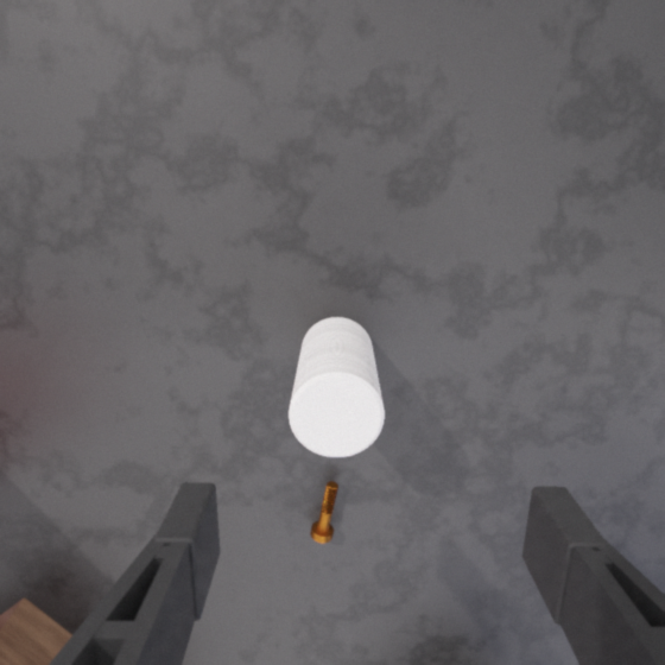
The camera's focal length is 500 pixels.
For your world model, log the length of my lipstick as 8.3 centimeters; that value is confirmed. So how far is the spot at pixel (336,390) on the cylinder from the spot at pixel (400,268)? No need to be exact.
7 centimeters
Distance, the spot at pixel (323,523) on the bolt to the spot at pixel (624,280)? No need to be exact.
17 centimeters
